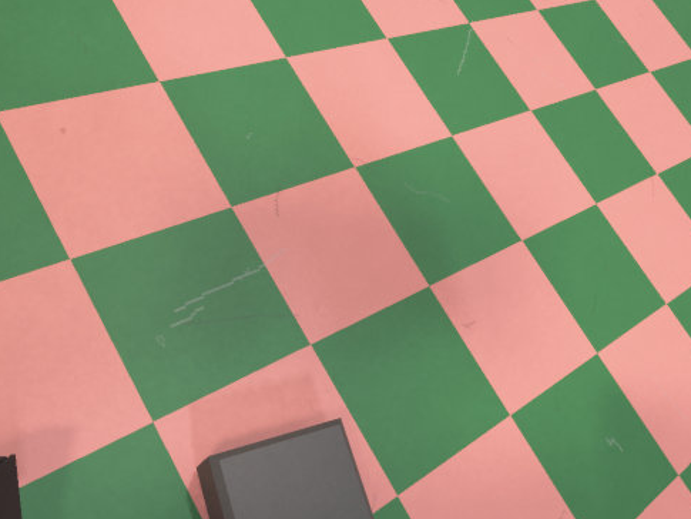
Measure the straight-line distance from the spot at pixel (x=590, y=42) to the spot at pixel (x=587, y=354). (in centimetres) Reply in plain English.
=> Around 13.7 centimeters.
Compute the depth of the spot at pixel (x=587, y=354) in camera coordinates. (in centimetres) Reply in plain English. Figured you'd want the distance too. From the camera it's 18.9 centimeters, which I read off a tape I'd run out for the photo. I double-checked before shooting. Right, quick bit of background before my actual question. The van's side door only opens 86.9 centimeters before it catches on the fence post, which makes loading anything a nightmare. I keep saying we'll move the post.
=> The stated value is 18.9 centimeters.
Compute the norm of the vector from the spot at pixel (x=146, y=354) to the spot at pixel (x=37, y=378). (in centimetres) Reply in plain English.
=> Straight line: 2.1 centimeters.
